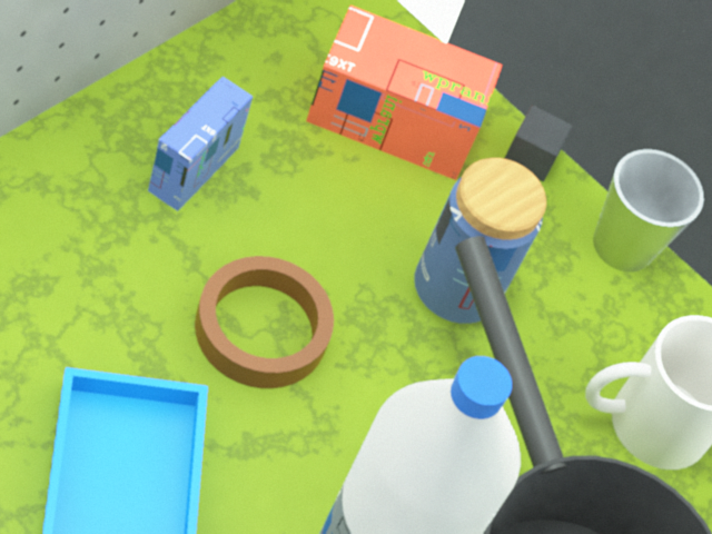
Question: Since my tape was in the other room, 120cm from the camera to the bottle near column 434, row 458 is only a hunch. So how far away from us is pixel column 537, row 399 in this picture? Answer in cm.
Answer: 118.7 cm

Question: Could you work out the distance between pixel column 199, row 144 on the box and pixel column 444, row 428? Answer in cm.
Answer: 41.4 cm

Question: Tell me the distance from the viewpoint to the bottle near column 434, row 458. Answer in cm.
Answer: 95.8 cm

